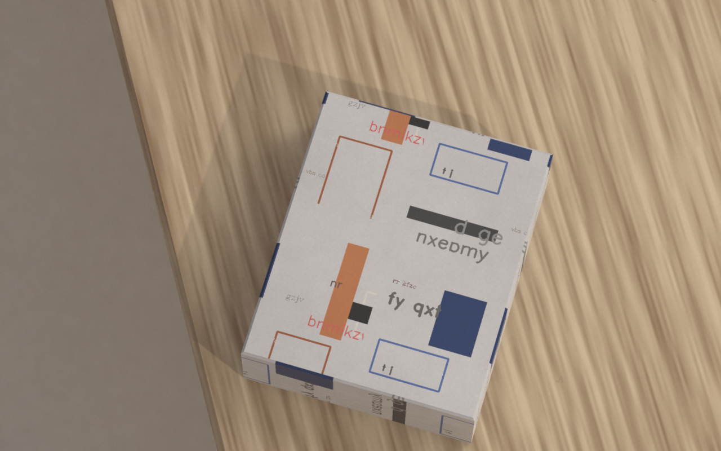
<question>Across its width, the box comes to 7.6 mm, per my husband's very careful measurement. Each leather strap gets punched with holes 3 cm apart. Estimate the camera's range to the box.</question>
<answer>around 91.2 cm</answer>
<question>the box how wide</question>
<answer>About 7.6 cm, going by the photo. Is 7.6 mm a typo?</answer>
